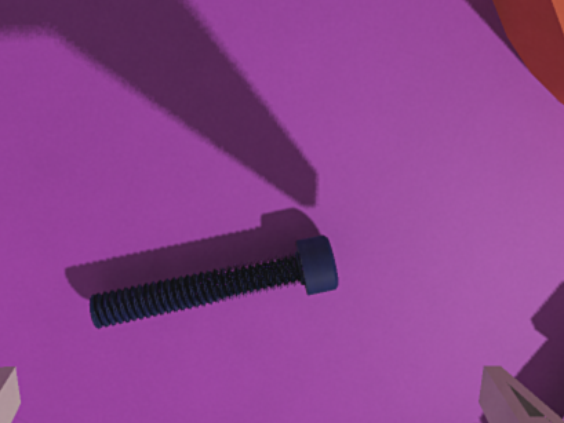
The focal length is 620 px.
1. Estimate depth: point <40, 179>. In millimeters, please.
130 mm.
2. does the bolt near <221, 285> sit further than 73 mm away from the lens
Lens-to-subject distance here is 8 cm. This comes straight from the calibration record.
Yes.
